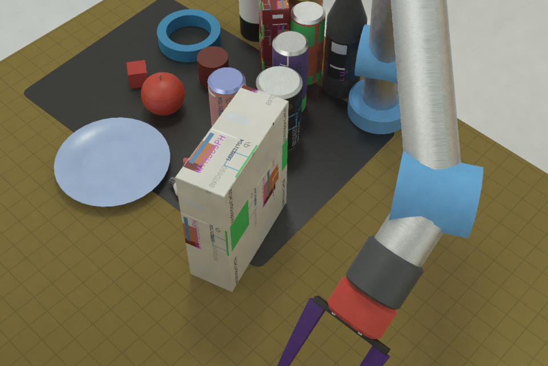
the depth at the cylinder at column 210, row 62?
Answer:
121.1 cm
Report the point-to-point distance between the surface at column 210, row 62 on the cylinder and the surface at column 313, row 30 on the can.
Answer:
17.3 cm
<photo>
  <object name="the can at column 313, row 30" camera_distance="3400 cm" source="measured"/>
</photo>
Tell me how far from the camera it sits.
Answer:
I think there's been a mix-up: it looks like 115.2 cm, not 3400 cm.
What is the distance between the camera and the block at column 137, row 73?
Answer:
122.1 cm
